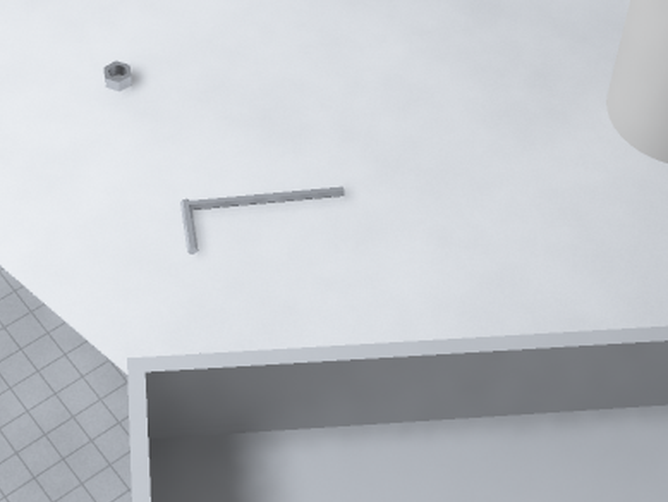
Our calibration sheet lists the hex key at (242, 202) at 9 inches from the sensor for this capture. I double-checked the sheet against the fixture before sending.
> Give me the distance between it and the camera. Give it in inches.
9 inches
